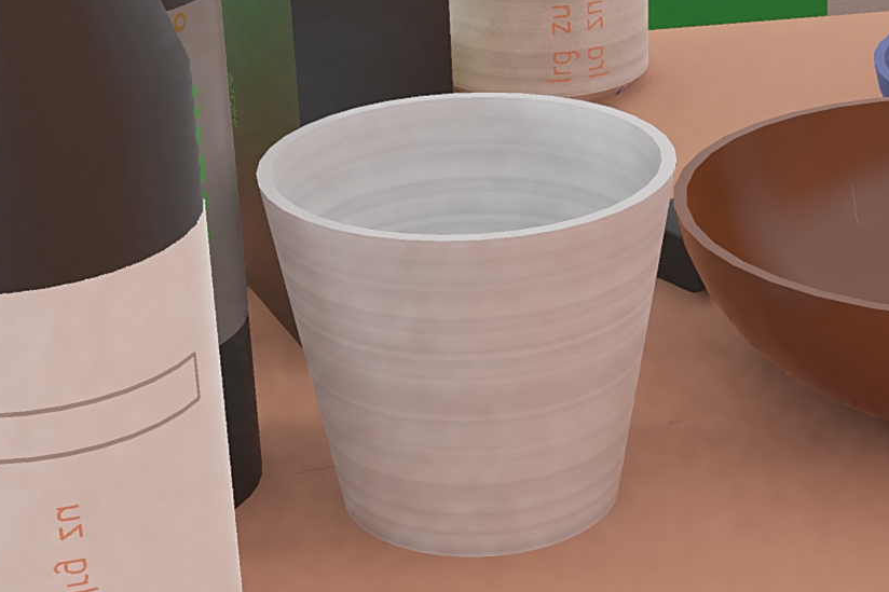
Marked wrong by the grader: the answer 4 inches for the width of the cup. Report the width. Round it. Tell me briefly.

Just about 3 inches.

